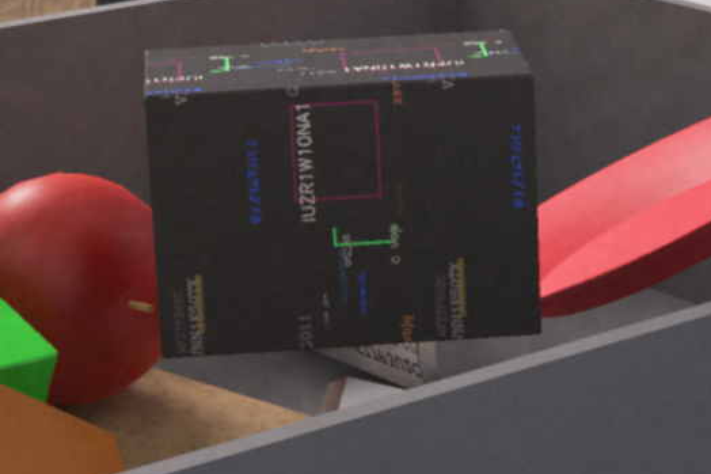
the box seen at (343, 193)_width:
0.114 metres.
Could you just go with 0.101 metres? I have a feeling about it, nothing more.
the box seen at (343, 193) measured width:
0.114 metres.
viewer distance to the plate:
1.028 metres.
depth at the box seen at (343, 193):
0.886 metres.
